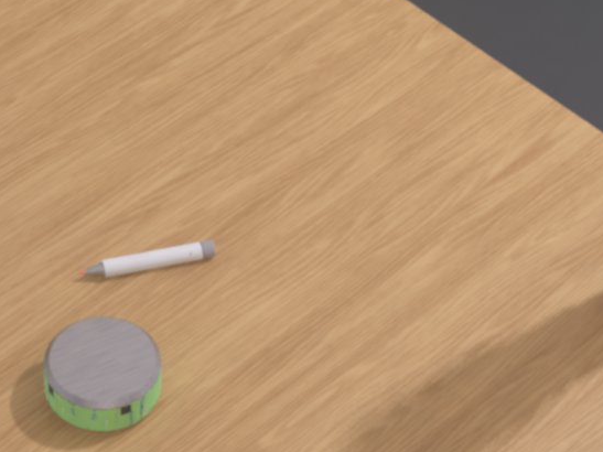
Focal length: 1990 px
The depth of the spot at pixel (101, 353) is 1.44 metres.
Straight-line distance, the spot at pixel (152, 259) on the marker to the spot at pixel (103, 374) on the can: 0.14 metres.
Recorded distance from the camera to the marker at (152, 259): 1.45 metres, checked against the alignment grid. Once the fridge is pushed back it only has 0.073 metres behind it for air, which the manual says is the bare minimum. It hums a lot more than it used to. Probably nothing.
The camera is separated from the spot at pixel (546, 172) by 1.55 metres.
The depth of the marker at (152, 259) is 1.45 metres.
